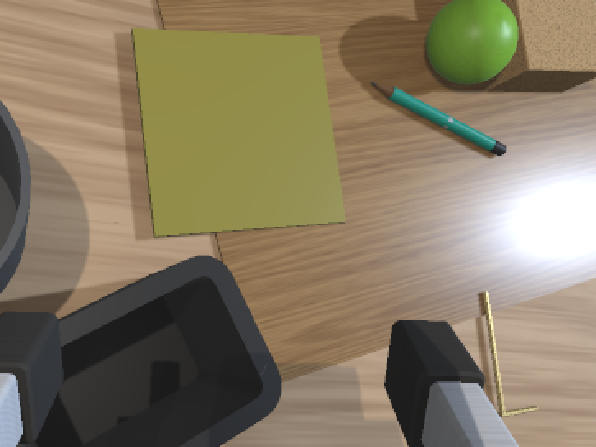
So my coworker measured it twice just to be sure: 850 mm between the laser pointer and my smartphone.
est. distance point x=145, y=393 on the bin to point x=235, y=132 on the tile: 142 mm.
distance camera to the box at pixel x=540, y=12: 391 mm.
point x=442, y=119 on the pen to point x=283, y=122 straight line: 106 mm.
